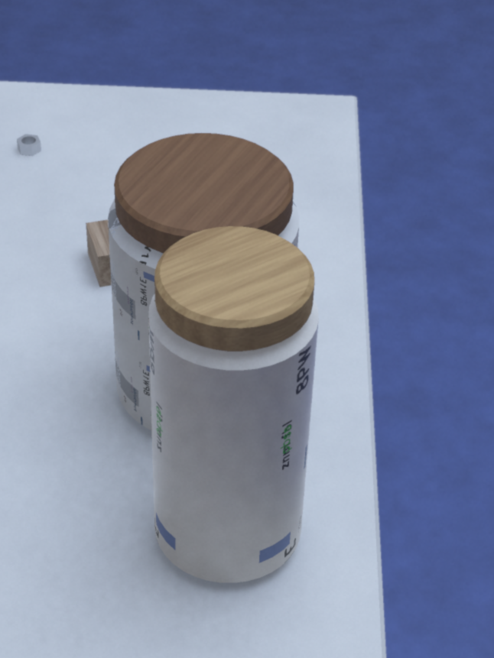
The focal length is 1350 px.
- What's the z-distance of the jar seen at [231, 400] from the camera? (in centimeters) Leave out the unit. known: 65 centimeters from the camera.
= 65
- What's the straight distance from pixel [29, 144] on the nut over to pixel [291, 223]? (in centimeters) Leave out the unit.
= 35.9
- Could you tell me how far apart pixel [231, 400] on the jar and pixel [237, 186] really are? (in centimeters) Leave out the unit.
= 15.7
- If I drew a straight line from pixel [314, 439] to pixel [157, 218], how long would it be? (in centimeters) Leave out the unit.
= 18.9
